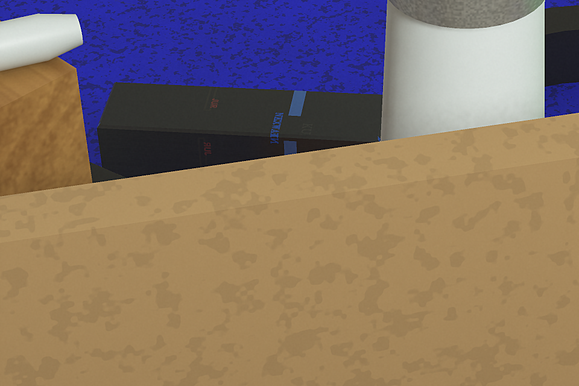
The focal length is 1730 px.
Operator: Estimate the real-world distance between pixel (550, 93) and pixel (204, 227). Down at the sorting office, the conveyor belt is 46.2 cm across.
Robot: 42 cm
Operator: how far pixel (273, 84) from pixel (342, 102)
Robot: 13.5 cm
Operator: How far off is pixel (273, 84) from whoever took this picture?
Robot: 67 cm
